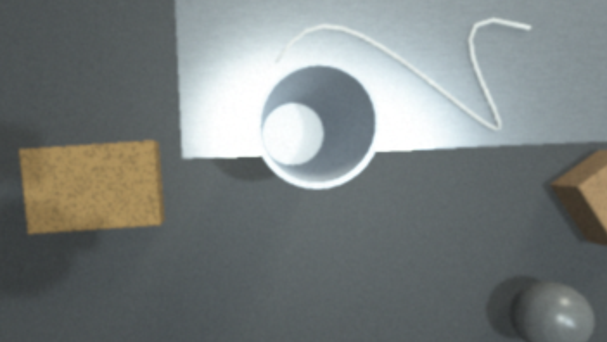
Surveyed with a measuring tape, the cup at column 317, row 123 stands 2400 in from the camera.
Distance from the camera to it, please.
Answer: I think there's been a mix-up: it looks like 16 in, not 2400 in.
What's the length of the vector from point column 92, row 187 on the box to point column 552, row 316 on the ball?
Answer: 14.5 in
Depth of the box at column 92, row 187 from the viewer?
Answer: 13.4 in
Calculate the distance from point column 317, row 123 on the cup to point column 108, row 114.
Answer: 6.9 in
